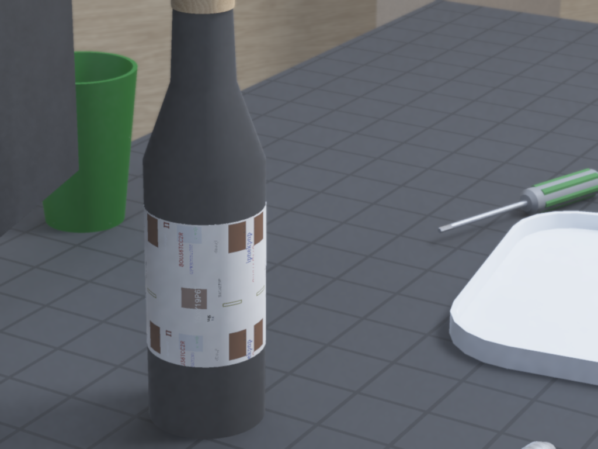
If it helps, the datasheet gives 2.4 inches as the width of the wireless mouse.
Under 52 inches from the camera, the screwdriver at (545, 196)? yep
